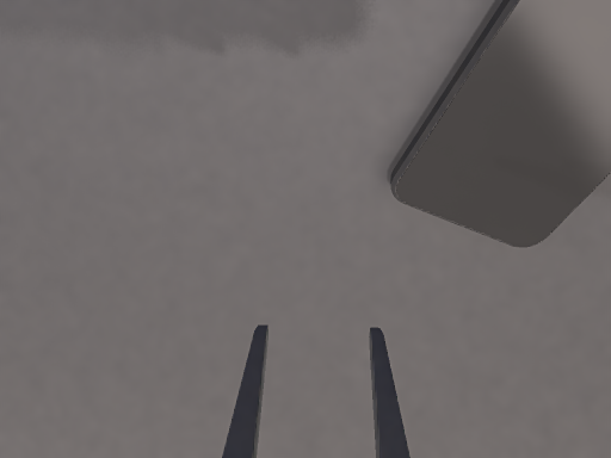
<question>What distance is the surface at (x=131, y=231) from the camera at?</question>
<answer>About 24.5 cm from the camera.</answer>
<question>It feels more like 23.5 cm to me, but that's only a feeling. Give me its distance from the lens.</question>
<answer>The surface at (x=131, y=231) sits about 24.5 cm away.</answer>
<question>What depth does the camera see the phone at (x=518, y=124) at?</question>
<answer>The camera is 18.7 cm from the phone at (x=518, y=124).</answer>
